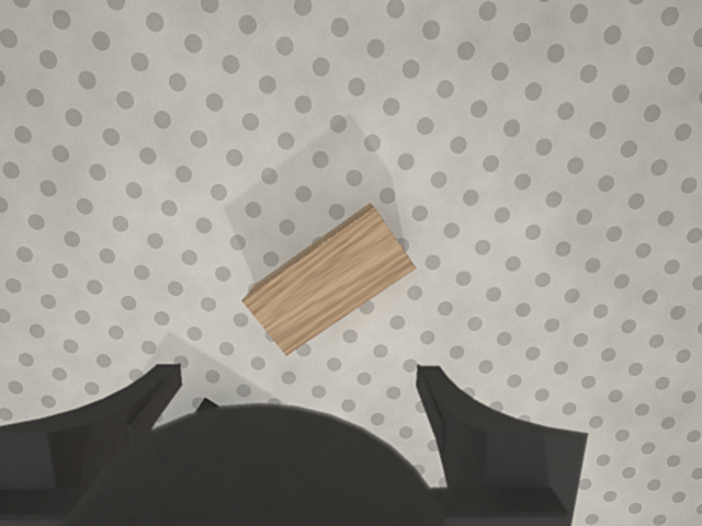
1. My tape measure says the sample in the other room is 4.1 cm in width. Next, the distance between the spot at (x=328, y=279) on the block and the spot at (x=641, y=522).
30 cm
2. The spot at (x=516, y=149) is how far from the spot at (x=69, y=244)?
27 cm
